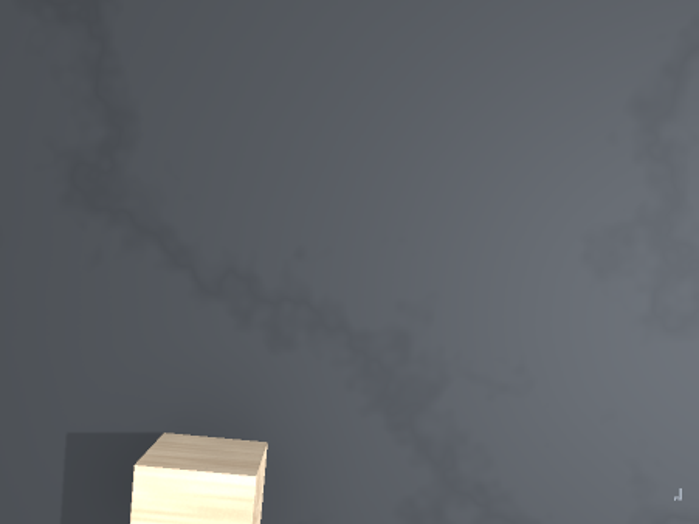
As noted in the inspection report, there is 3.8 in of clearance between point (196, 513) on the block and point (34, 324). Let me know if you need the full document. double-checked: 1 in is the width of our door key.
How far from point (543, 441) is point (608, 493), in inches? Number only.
1.3
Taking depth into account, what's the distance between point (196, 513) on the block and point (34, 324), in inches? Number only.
3.8
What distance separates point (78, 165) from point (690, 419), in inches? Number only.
9.8
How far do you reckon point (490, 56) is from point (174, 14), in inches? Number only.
4.5
